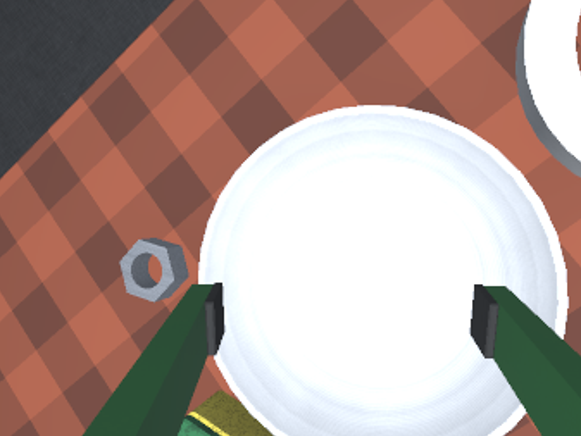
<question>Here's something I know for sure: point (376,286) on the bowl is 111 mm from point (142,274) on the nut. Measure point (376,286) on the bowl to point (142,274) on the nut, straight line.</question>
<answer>You said it's 111 mm.</answer>
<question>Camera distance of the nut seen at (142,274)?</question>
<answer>That's 241 mm.</answer>
